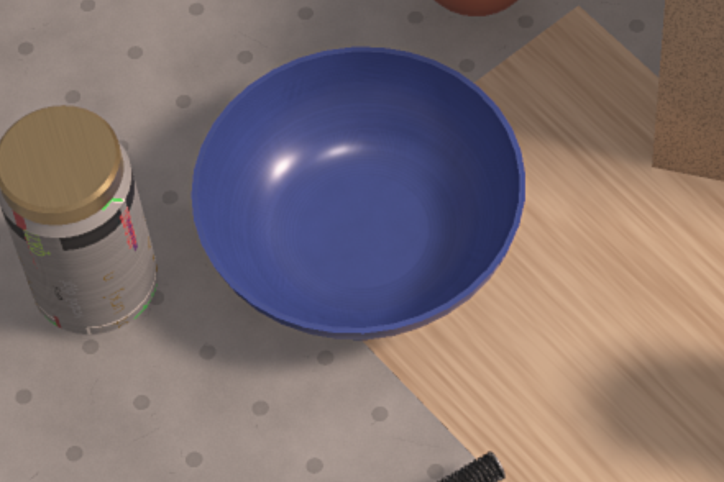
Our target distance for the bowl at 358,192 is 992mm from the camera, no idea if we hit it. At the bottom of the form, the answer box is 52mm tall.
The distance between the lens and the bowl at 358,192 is 1304mm.
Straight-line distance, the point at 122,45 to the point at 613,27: 262mm.
